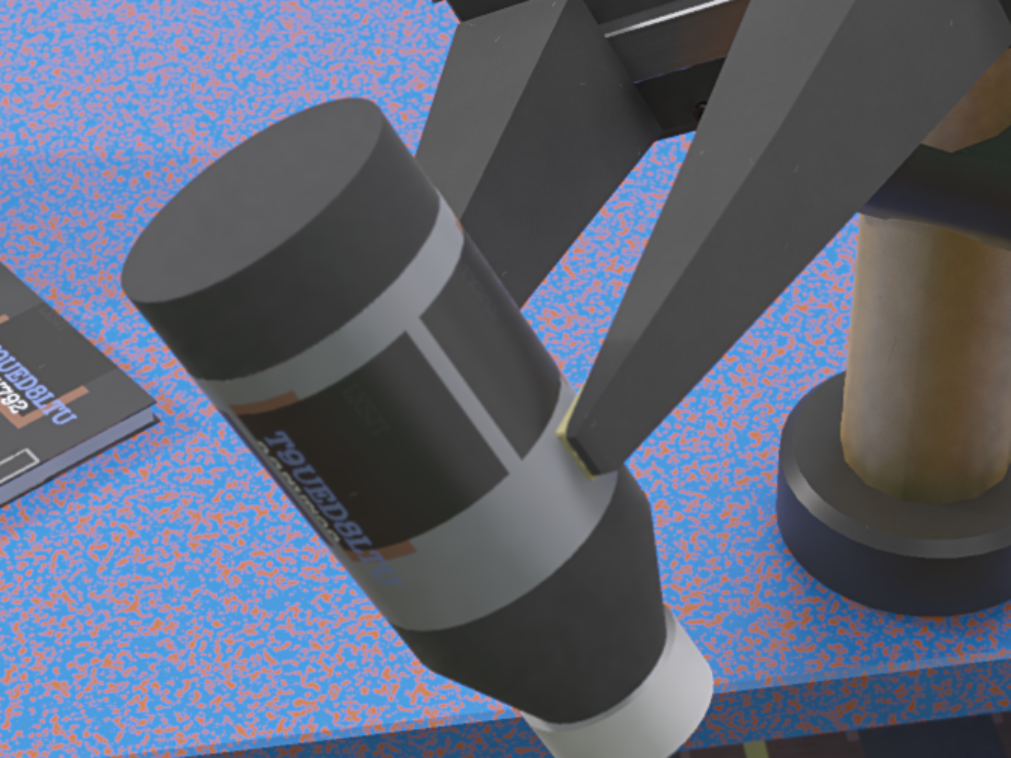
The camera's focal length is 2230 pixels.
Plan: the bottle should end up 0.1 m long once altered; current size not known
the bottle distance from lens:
0.32 m
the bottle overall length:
0.12 m
